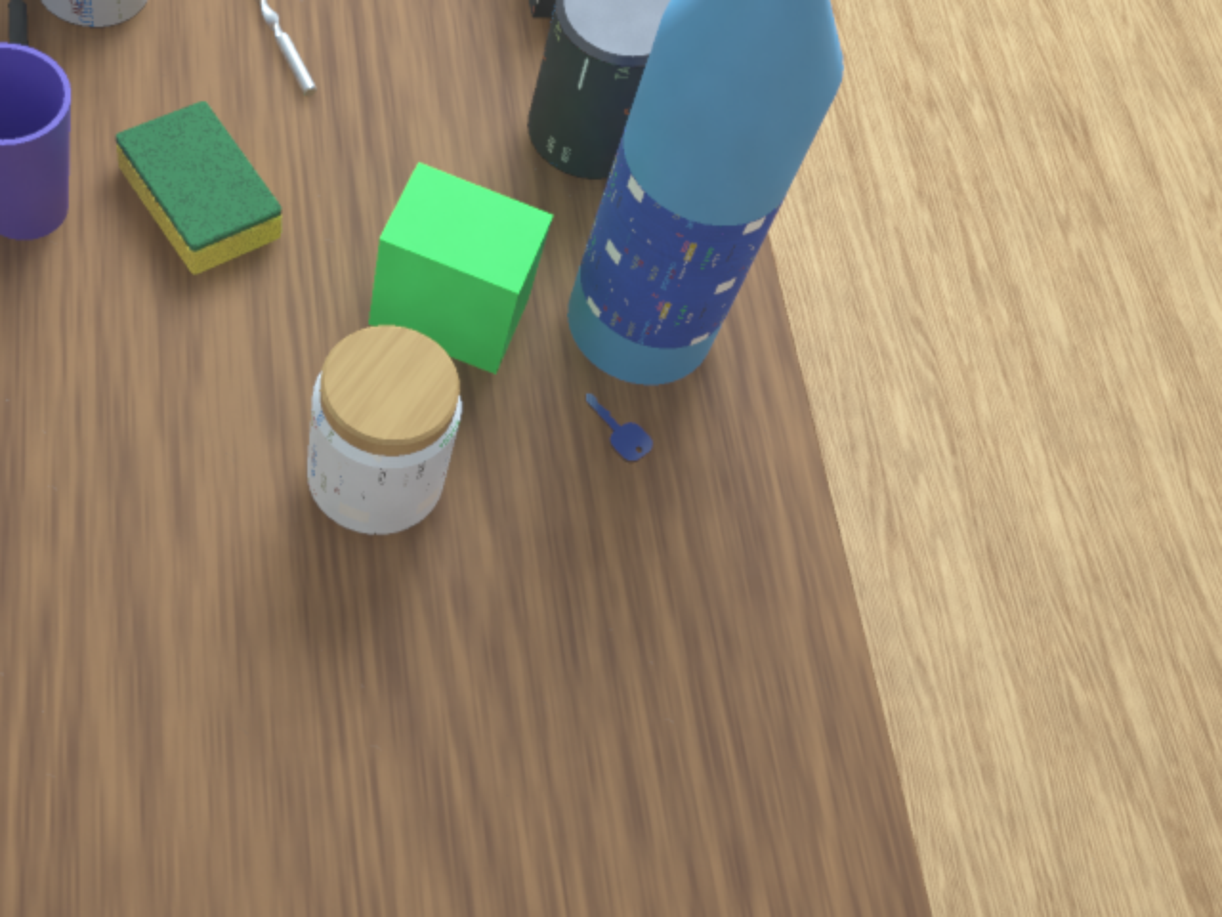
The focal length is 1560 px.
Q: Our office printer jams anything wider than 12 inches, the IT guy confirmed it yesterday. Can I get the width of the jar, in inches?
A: 2.7 inches
